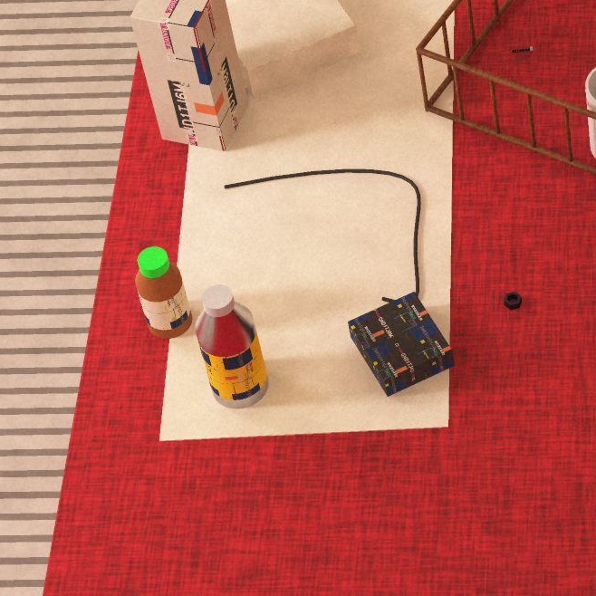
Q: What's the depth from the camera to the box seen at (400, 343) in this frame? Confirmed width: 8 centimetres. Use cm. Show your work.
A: Physical span: about 8.0 cm (given)
Opposite edges: (365, 360), (437, 327)
Span in the image = sqrt((437 - 365)^2 + (360 - 327)^2) = 79 px
Focal length: about 2650 px
Depth = focal length * physical span / span in the image = 2650 * 8.0 / 79 = 268.4 cm
